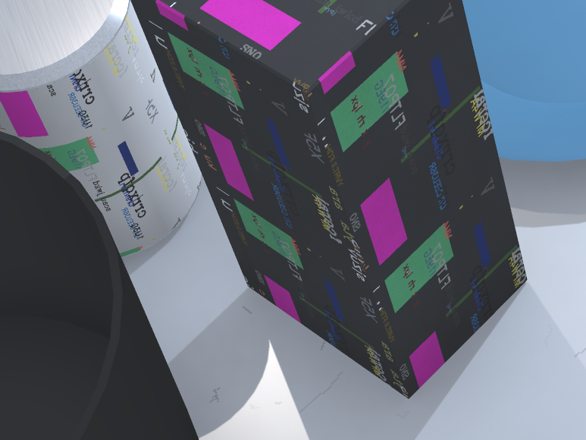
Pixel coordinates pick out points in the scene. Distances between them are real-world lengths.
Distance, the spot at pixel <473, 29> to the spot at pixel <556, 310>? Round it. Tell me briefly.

It comes to 14 cm.

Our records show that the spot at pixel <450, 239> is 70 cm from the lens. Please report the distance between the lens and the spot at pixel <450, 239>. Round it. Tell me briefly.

Depth: 70 cm.

